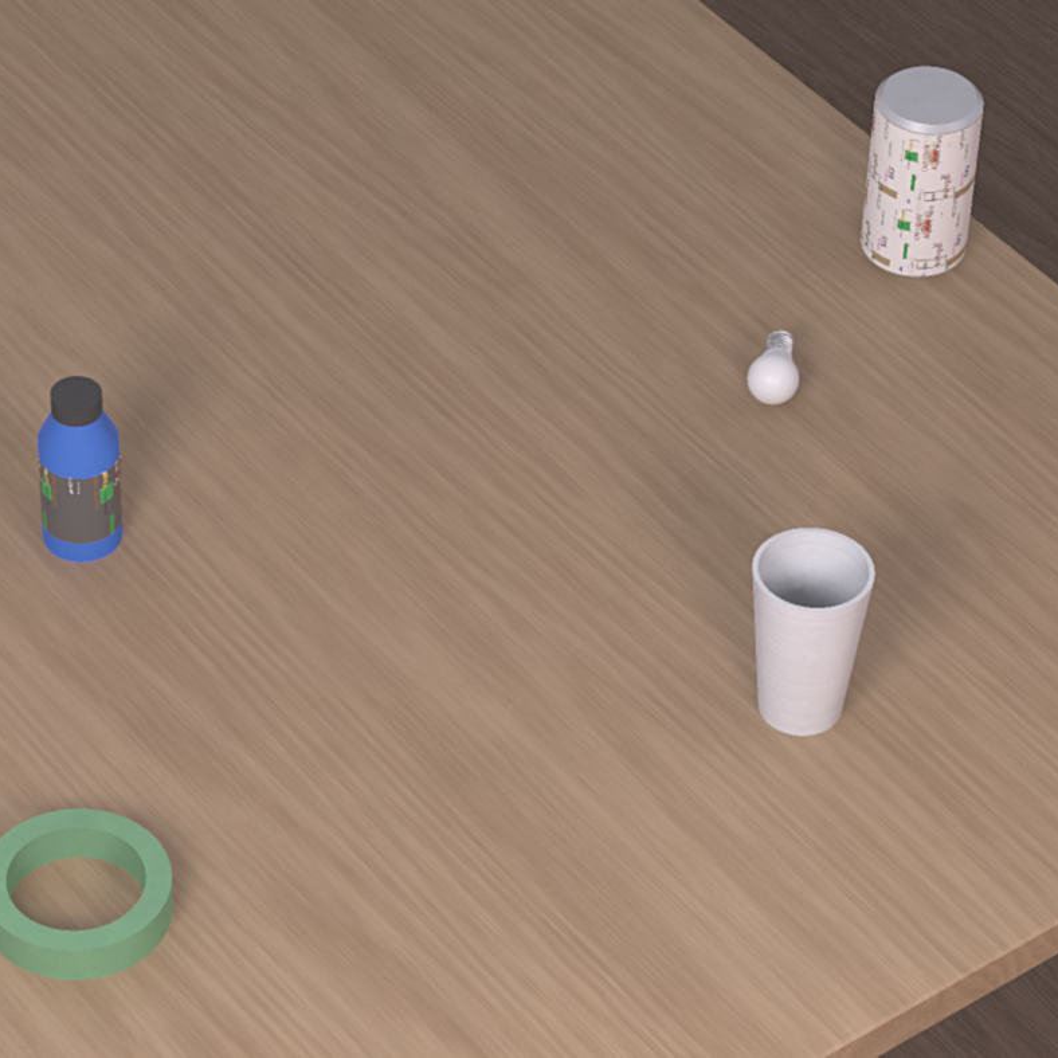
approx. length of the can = 0.13 meters.
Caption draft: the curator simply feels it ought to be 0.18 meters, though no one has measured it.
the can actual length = 0.13 meters.
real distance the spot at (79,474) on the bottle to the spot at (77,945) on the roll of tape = 0.33 meters.
